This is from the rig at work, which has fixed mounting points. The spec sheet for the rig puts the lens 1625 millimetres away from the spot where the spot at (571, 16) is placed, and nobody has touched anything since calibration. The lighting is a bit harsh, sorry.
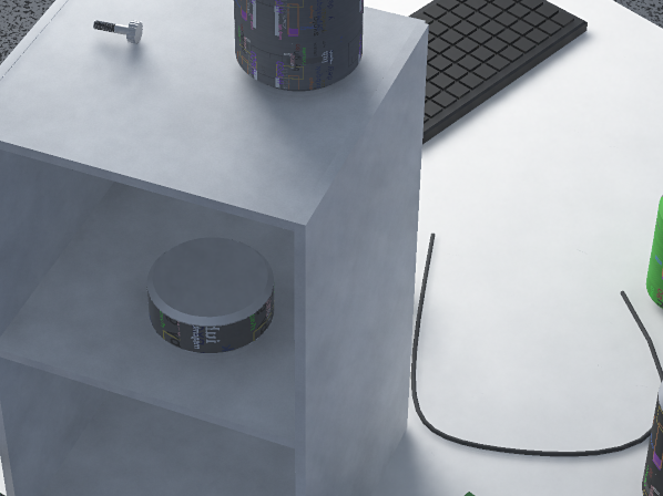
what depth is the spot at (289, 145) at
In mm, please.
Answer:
Depth: 1011 millimetres.
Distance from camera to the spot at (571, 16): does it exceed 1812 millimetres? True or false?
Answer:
False.
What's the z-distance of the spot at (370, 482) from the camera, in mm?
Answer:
1252 millimetres from the camera.
